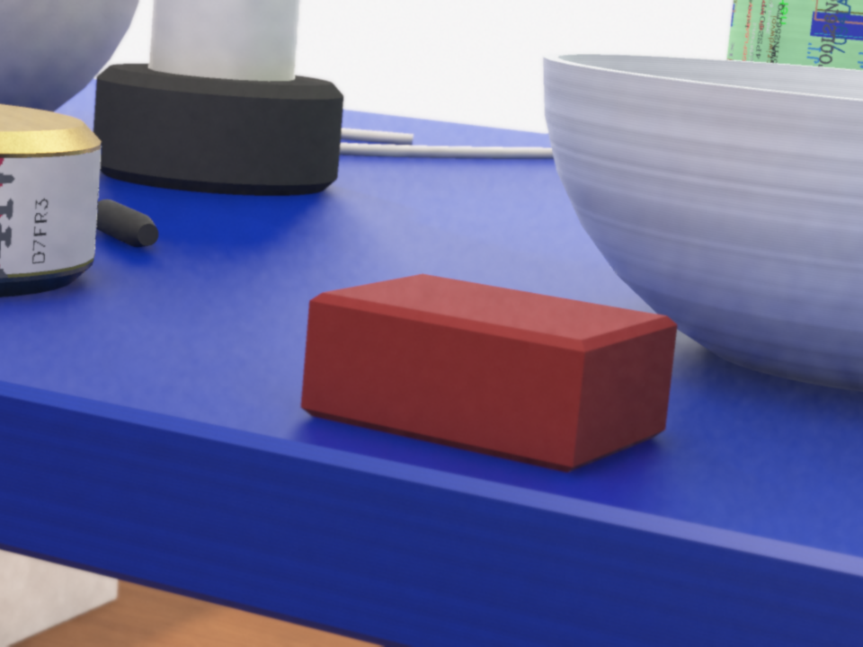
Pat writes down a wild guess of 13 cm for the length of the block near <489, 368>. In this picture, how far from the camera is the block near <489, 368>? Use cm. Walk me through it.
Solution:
Actual size ≈ 6.2 cm
Opposite edges: (306, 340), (668, 403)
Apparent size = √((668 - 306)² + (403 - 340)²) = 367 px
Focal length ≈ 2030 px
Distance = focal length × actual size / apparent size = 2030 × 6.2 / 367 = 34.3 cm
